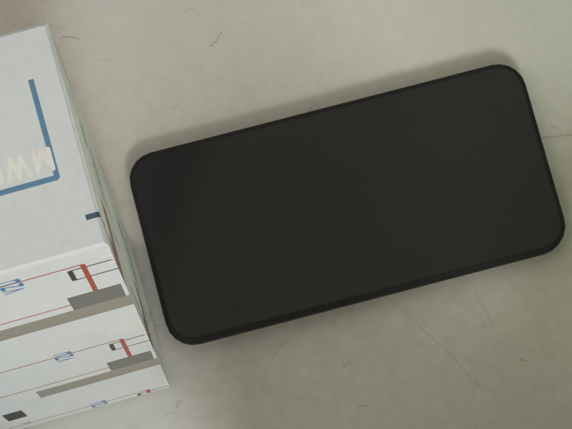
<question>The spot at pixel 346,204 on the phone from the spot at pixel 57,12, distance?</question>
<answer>Roughly 0.13 m in a straight line.</answer>
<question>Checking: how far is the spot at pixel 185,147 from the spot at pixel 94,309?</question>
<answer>Looks like 0.23 m.</answer>
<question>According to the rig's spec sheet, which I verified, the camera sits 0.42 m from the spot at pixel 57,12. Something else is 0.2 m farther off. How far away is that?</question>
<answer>It works out to 0.62 m.</answer>
